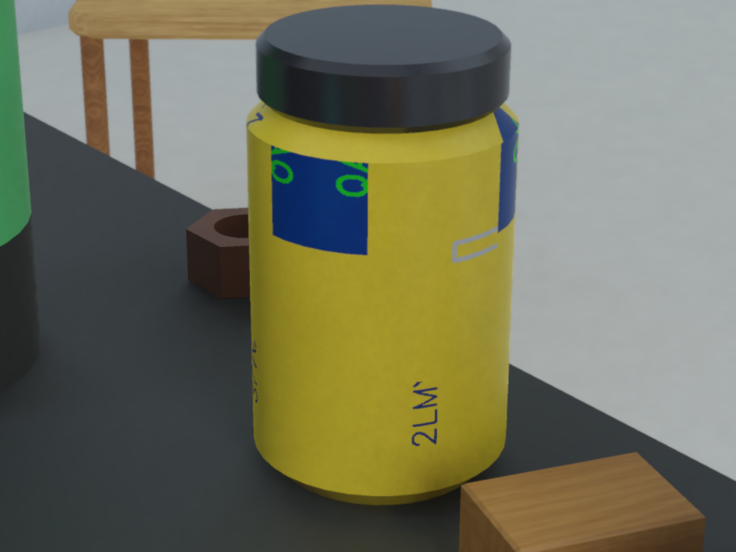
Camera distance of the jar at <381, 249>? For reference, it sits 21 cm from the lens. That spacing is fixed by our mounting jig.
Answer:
That's given as 21 cm.
